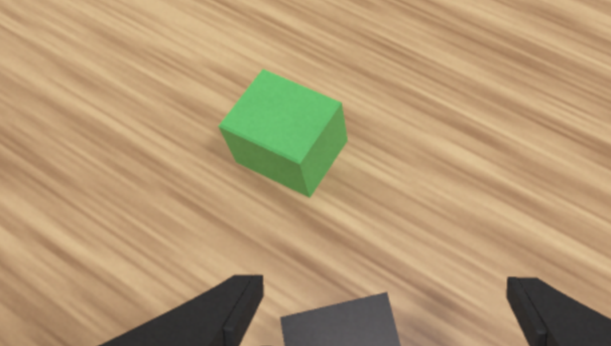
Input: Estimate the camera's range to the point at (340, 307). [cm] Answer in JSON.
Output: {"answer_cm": 16}
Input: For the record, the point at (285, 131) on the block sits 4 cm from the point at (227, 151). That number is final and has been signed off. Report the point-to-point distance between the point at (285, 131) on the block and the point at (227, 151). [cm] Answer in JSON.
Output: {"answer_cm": 4}
